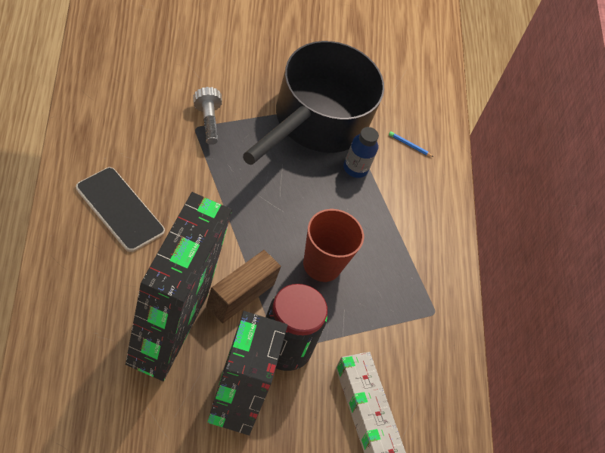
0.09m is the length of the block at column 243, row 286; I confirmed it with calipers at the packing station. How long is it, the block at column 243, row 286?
0.09m
